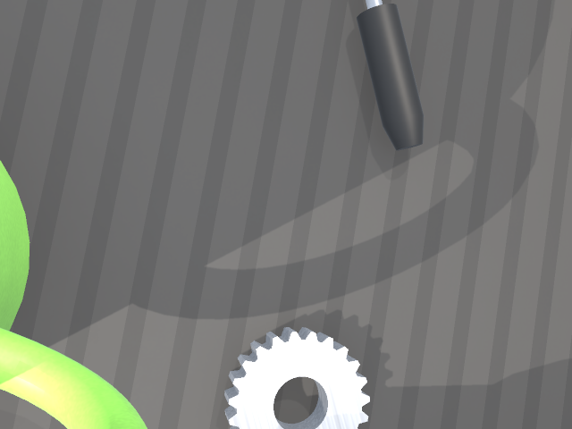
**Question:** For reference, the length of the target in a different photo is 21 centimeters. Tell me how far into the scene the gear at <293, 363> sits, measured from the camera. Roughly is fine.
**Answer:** Looks like 13 centimeters.

